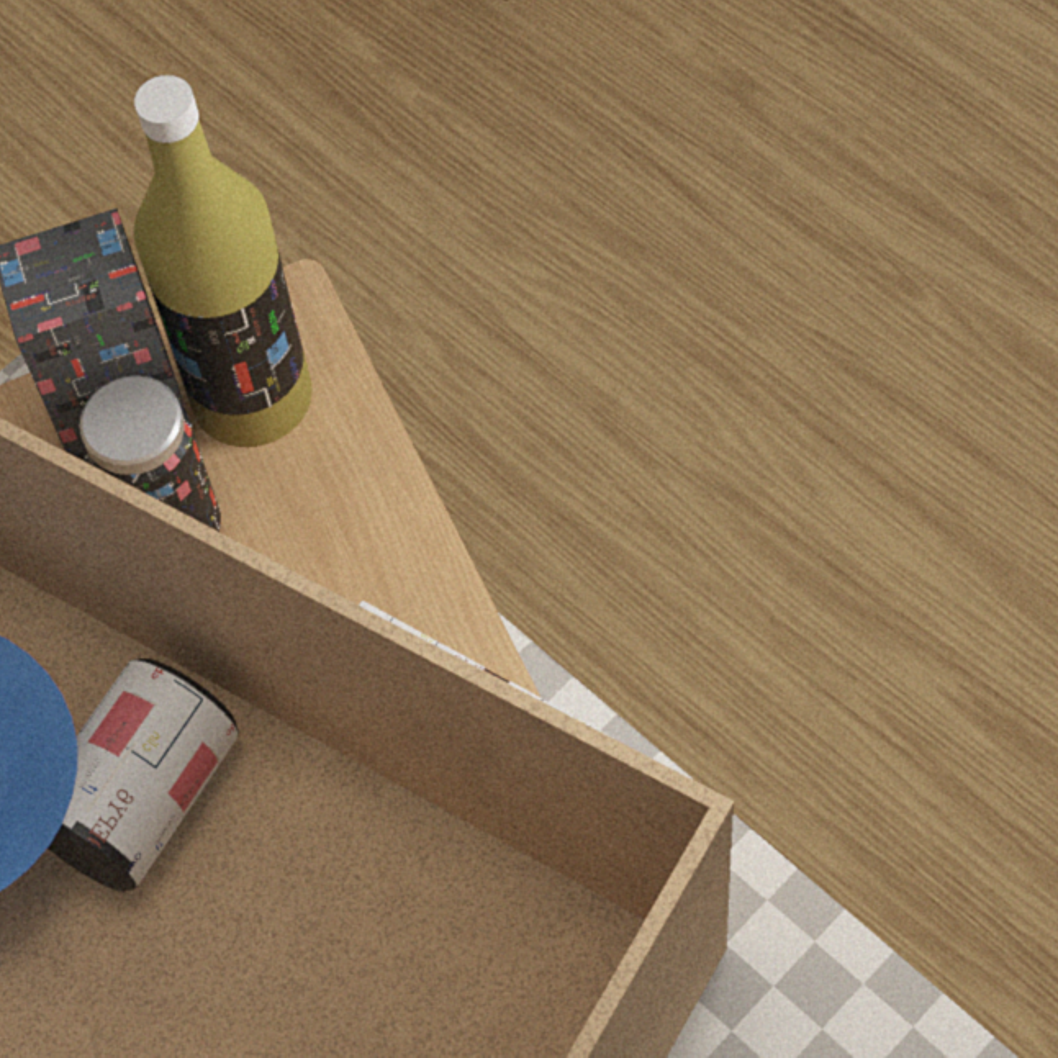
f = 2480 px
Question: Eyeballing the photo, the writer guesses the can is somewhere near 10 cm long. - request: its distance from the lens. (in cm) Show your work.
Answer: True size ≈ 11.9 cm
Edges: (70, 865), (194, 682)
Size in the image = √((194 − 70)² + (865 − 682)²) = 221 px
Distance = focal length × true size ÷ size in the image = 2480 × 11.9 ÷ 221 = 133.5 cm
